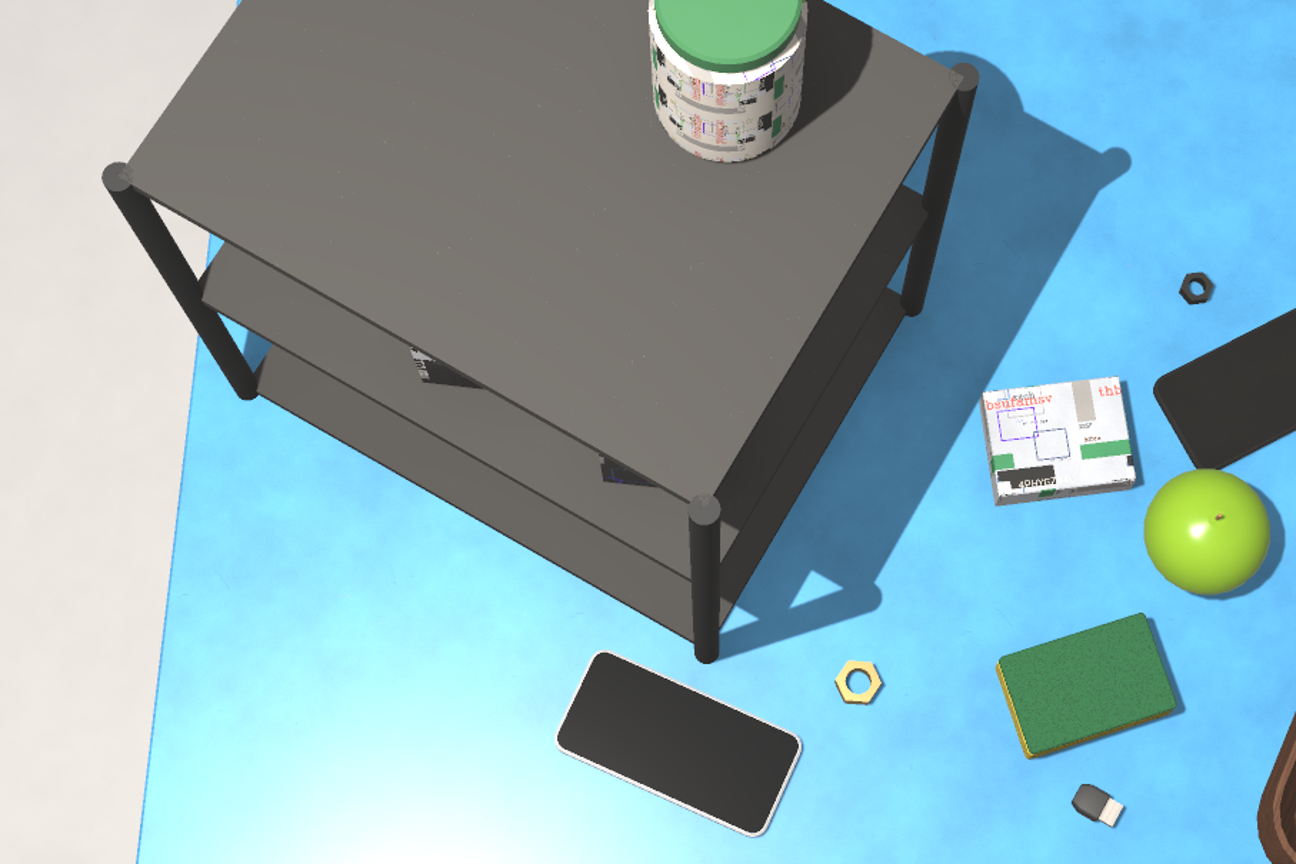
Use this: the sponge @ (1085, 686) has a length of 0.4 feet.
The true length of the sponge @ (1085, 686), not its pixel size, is 0.4 feet.
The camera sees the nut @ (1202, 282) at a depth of 7.2 feet.
